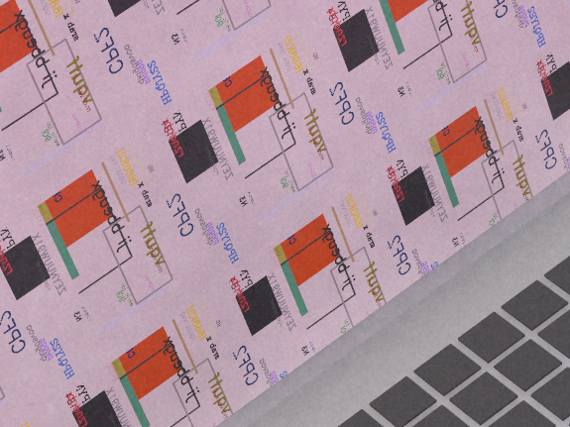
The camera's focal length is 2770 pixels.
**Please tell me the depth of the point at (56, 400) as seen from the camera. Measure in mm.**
around 865 mm

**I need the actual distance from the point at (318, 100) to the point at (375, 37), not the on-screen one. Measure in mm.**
around 27 mm

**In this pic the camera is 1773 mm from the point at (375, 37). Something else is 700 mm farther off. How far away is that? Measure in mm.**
2473 mm

